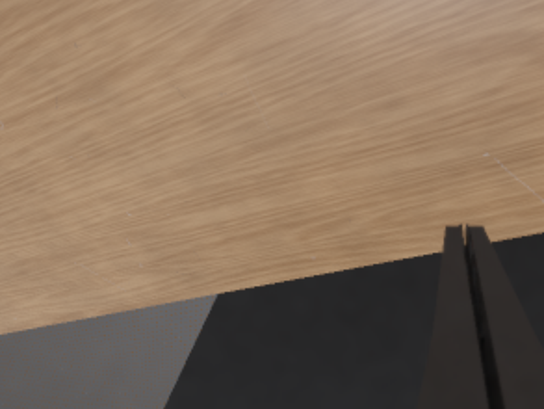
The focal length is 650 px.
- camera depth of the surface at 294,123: 0.346 metres.
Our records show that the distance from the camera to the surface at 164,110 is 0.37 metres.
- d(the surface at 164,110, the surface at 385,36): 0.141 metres.
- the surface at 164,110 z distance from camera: 0.37 metres.
